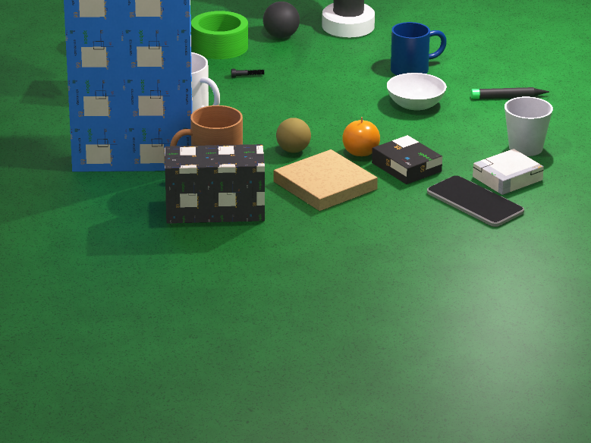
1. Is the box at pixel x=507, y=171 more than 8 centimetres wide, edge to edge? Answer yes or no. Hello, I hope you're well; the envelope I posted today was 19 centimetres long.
yes
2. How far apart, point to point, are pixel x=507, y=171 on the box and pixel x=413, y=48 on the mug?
41 centimetres
